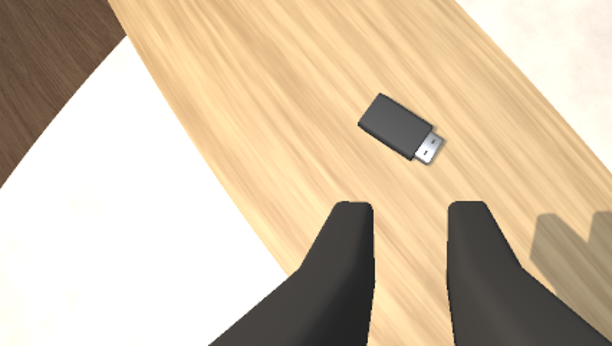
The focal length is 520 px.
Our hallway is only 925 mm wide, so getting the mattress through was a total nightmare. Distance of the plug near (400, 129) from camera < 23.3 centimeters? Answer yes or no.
No.
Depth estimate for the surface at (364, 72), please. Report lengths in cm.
About 33.5 centimeters.
